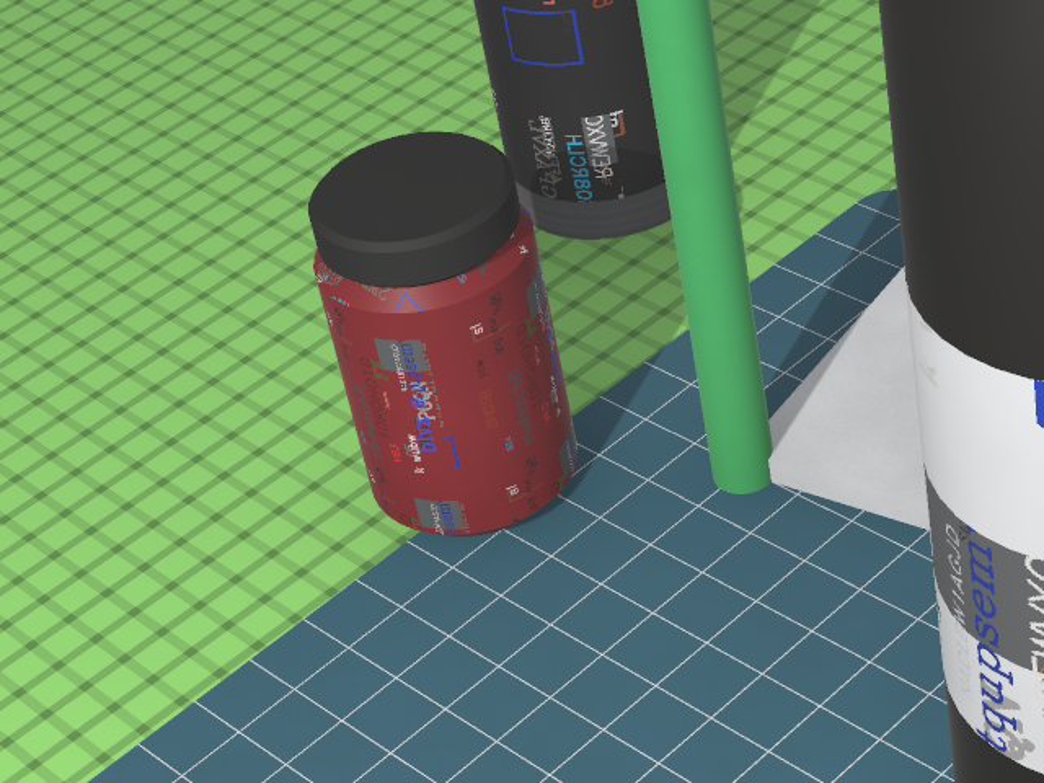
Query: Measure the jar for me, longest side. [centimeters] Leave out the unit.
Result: 11.4
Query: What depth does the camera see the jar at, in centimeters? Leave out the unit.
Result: 71.1
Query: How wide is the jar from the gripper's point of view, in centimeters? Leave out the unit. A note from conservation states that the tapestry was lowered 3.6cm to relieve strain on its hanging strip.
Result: 6
